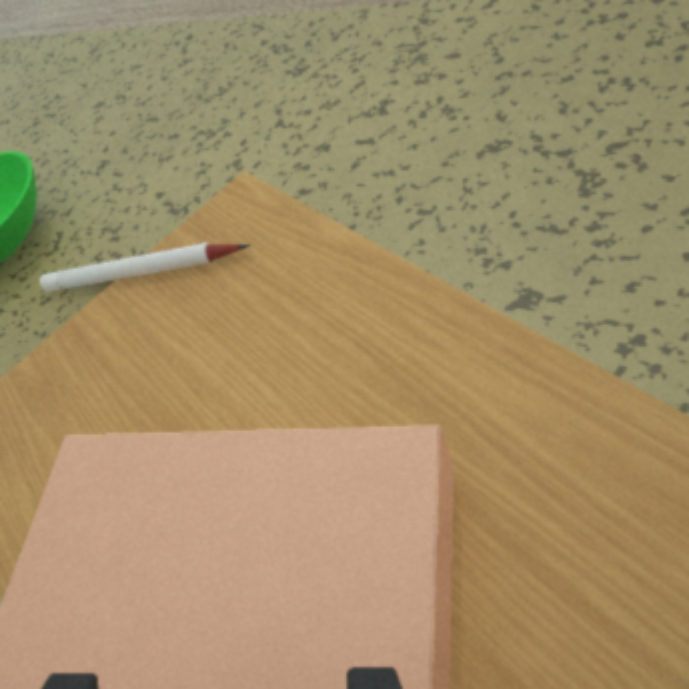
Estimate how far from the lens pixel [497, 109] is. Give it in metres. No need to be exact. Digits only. 0.29
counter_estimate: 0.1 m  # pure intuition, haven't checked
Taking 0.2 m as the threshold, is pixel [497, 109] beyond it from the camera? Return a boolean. True
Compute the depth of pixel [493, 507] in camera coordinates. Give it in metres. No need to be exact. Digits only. 0.18
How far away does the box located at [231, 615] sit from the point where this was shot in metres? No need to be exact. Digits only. 0.15
